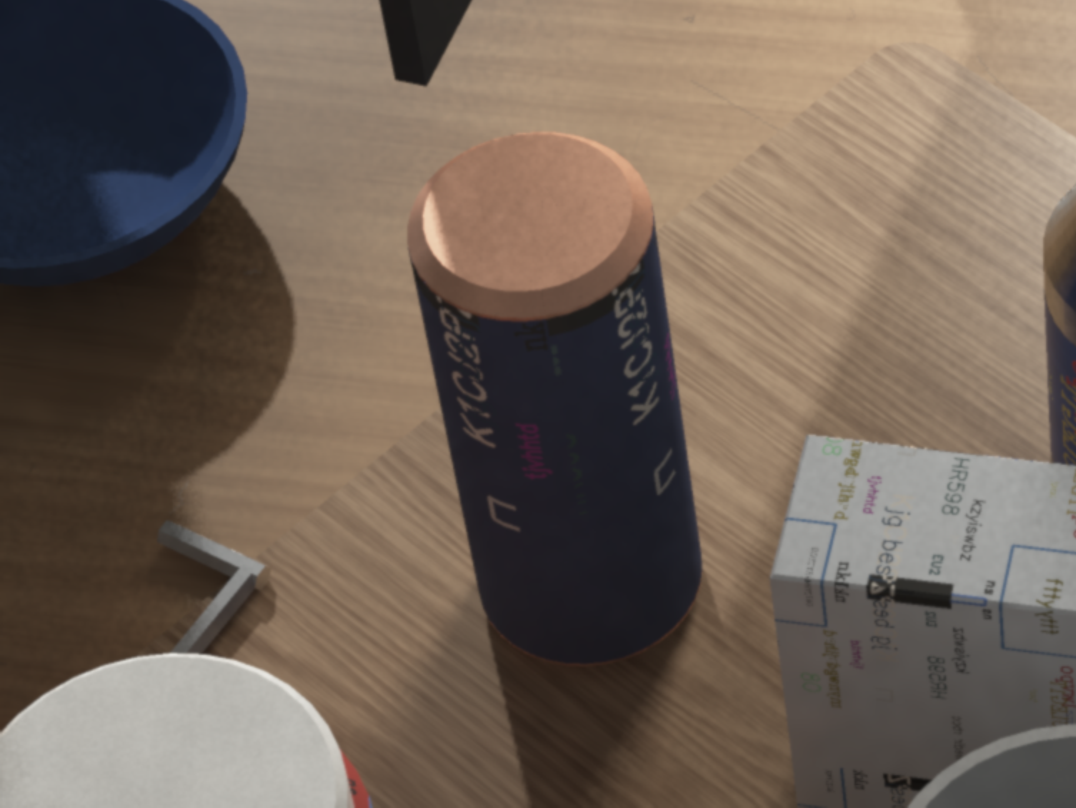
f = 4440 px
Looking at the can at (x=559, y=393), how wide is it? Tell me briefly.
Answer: 5.1 centimetres
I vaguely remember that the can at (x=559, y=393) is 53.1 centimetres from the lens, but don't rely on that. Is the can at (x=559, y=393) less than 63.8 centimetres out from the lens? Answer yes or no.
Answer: No.
